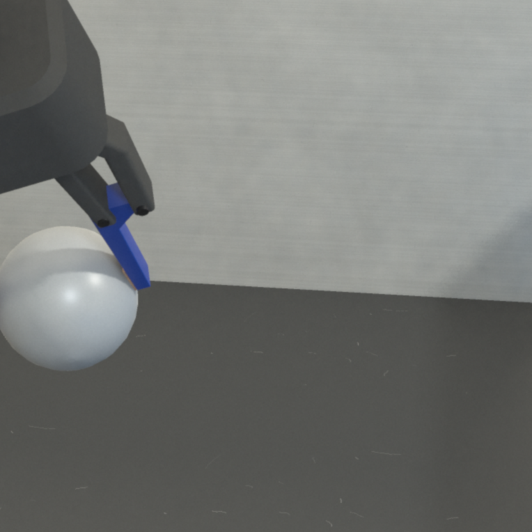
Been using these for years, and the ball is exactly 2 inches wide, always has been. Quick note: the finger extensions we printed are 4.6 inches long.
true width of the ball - 2 inches
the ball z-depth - 24 inches
